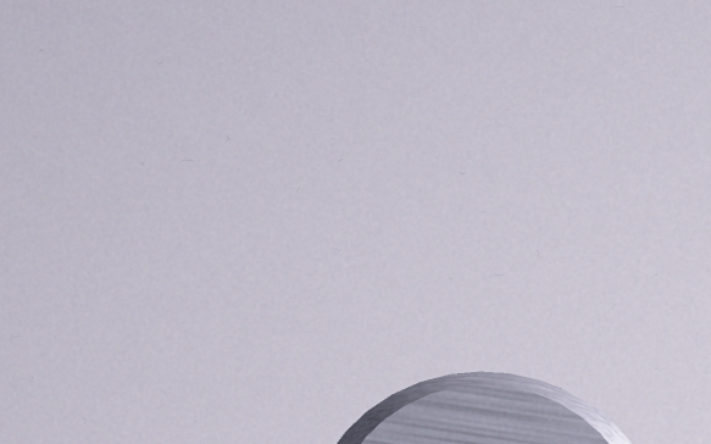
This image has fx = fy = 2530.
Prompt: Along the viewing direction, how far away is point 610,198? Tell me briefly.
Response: The depth is 60.7in.

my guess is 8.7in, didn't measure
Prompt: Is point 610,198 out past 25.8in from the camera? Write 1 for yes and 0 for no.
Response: 1

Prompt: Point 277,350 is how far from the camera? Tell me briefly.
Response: Roughly 58.9in.

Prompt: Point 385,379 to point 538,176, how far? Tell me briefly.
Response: It's about 6.5in.

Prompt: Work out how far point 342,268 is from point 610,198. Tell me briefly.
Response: Approximately 6.7in.

